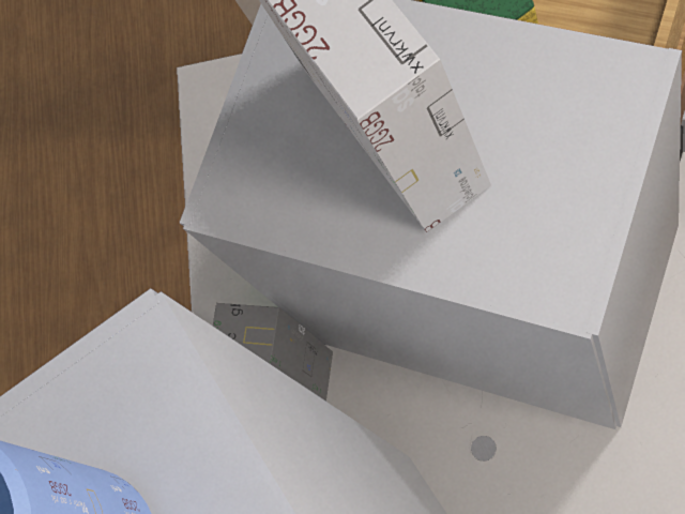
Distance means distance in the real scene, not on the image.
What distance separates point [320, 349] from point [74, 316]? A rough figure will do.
47 inches
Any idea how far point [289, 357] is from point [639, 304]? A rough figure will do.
13 inches
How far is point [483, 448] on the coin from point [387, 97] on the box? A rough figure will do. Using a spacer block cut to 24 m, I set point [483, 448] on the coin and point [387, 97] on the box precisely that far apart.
I think there's been a mix-up: it looks like 24 inches, not 24 m.
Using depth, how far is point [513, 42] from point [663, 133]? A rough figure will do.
5 inches
